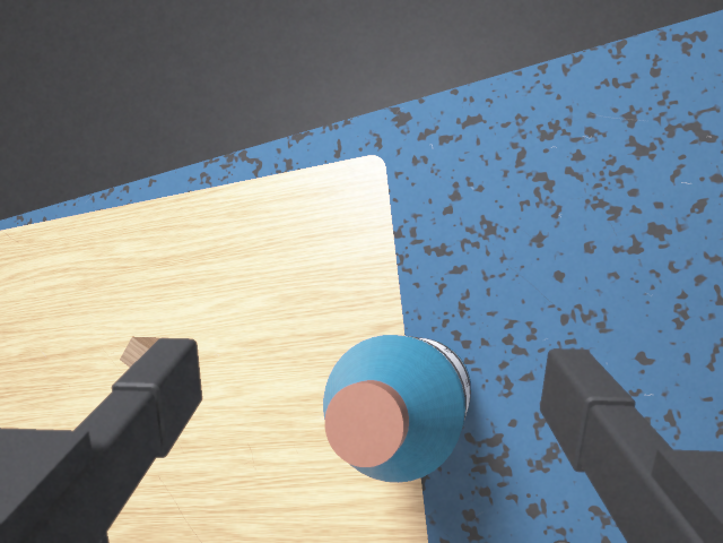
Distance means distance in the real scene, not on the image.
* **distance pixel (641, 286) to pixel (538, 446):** 126mm
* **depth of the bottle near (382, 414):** 171mm
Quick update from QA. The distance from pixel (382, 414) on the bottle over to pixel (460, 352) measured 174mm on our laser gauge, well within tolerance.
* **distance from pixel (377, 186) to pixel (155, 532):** 325mm
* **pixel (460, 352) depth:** 333mm
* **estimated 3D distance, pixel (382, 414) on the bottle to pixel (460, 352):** 174mm
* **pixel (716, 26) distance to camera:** 322mm
